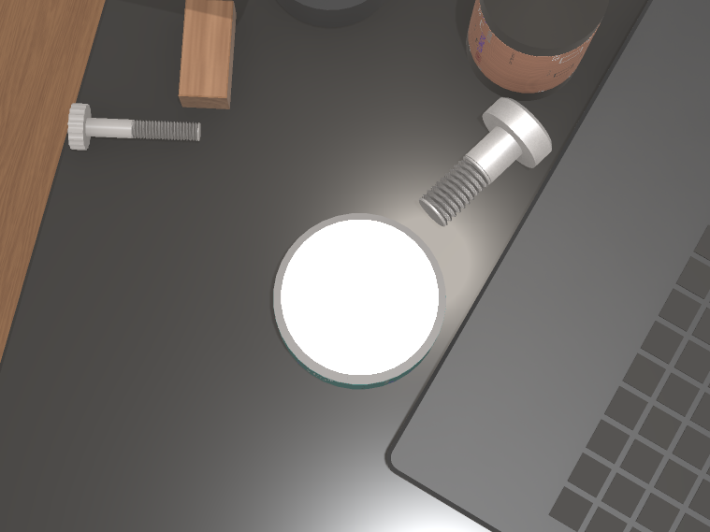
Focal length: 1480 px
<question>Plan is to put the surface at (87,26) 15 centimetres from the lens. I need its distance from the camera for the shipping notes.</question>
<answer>roughly 148 centimetres</answer>
